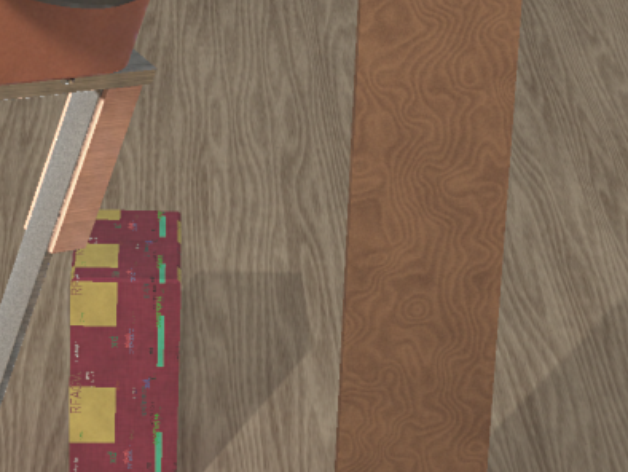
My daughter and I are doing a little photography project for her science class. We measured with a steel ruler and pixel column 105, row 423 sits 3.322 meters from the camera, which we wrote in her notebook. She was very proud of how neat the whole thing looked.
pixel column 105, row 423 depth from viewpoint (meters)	3.322
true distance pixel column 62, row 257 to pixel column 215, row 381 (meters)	0.478
